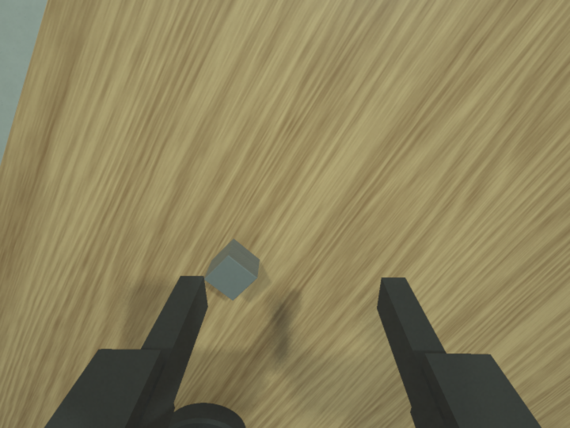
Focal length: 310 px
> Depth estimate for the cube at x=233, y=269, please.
~24 cm
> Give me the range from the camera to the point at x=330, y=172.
~24 cm
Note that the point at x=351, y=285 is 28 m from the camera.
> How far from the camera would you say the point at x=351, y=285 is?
That 28 m doesn't fit this picture. I'd estimate 28 cm.
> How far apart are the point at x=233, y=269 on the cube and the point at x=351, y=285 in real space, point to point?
~11 cm
